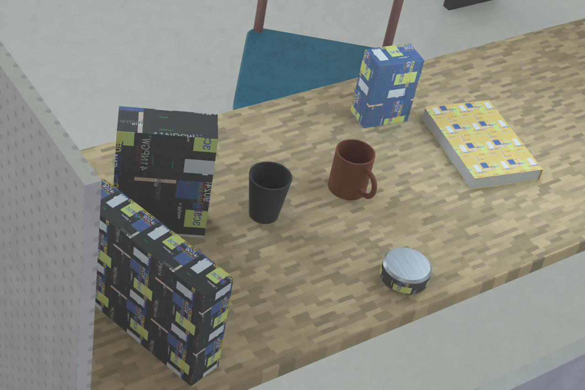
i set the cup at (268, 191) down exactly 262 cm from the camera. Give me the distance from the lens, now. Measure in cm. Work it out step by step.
Distance = 262.0 cm (your figure)
Answer: 262.0 cm
